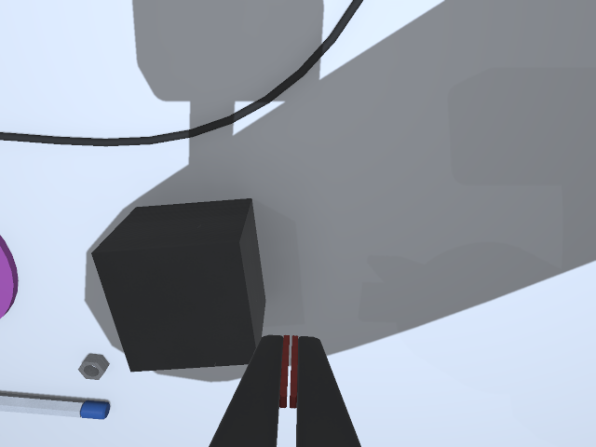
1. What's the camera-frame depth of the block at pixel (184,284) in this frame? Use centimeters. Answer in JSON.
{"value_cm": 15.6}
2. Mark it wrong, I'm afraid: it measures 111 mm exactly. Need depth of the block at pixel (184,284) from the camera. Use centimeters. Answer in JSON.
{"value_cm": 11.1}
